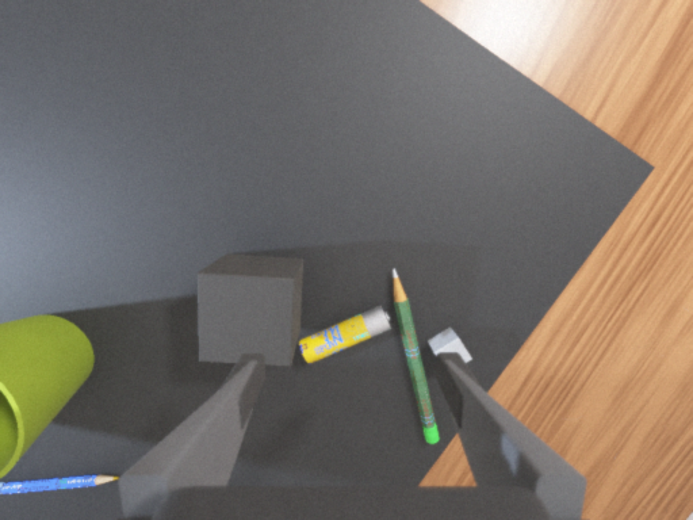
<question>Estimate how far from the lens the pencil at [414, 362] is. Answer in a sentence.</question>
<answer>The scene depth at the pencil at [414, 362] is 10.3 in.</answer>
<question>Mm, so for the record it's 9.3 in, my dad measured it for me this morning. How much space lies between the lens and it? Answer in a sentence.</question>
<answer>The camera sees the pencil at [414, 362] at a depth of 9.3 in.</answer>
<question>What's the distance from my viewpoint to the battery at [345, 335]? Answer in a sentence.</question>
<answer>The distance between the lens and the battery at [345, 335] is 8.8 in.</answer>
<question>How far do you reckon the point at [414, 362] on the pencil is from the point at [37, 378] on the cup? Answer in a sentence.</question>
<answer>Measured point to point, the point at [414, 362] on the pencil and the point at [37, 378] on the cup are 8.5 in apart.</answer>
